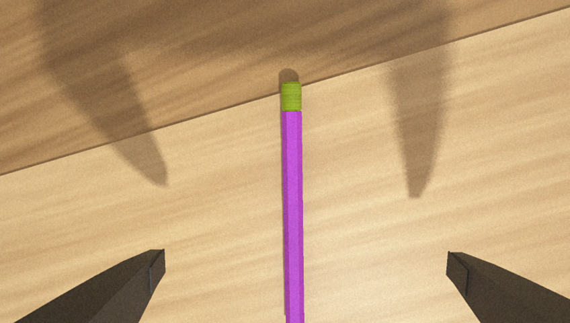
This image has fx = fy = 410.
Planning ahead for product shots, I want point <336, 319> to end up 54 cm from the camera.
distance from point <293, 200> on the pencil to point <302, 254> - 2.7 cm
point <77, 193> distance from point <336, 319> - 14 cm
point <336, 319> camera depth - 20 cm
